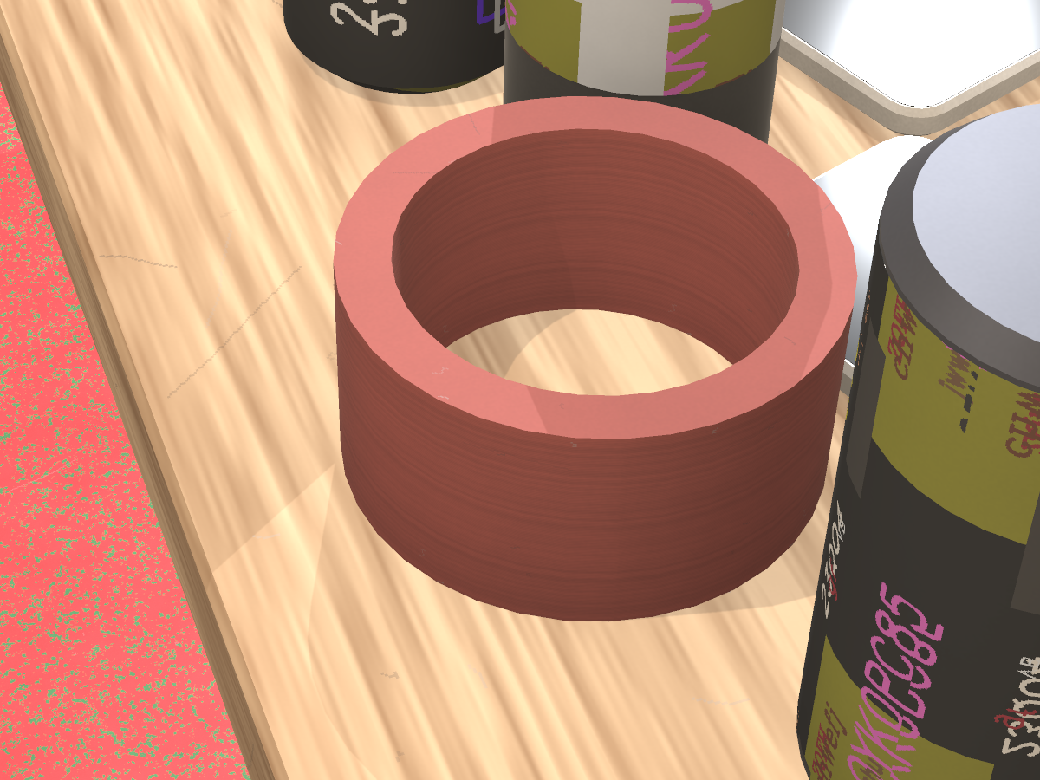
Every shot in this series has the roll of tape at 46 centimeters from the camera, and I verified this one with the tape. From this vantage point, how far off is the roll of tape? 46 centimeters
